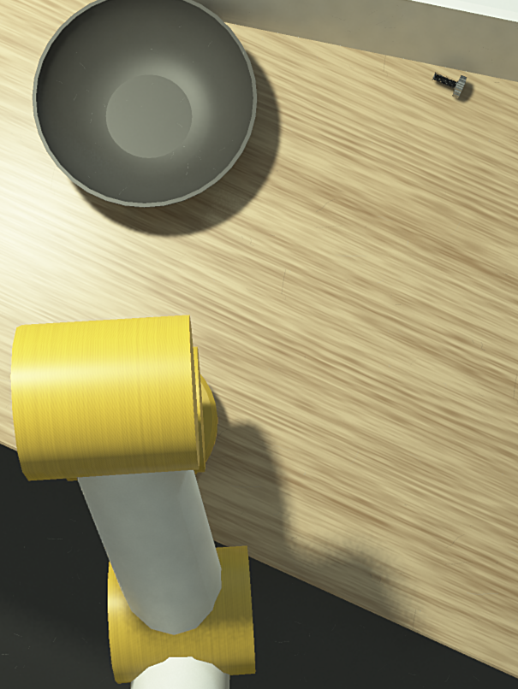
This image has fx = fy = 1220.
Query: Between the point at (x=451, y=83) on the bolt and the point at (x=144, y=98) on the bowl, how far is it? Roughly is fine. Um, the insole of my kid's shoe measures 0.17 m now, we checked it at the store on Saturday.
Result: approximately 0.26 m
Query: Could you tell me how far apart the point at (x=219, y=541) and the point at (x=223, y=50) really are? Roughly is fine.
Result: approximately 0.41 m
